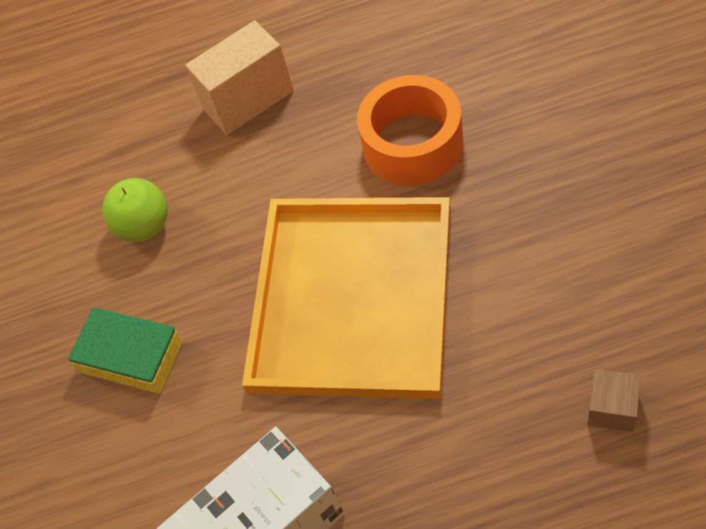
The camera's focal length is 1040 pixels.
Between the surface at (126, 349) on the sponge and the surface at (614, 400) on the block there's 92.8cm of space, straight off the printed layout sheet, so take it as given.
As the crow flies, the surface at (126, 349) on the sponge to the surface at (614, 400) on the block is 92.8cm.
